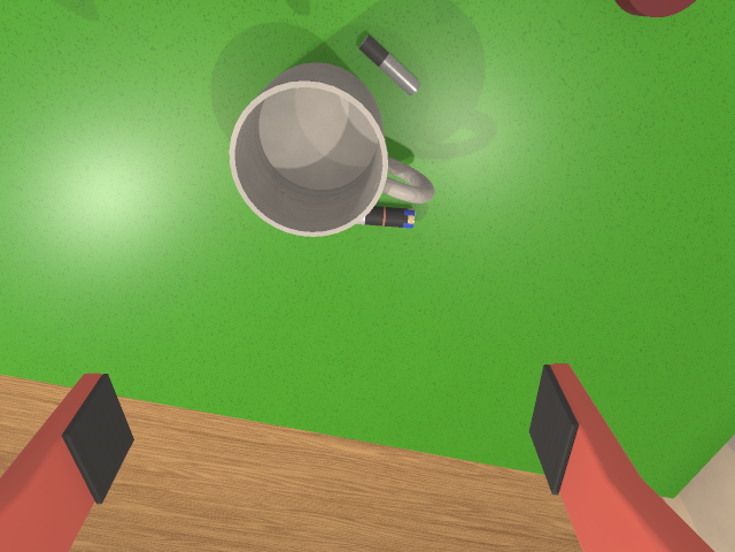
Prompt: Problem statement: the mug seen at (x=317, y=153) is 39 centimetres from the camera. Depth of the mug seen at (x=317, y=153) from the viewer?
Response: 39 centimetres.

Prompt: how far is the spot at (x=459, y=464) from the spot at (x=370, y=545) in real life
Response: 57 centimetres.

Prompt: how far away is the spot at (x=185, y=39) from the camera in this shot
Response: 35 centimetres.

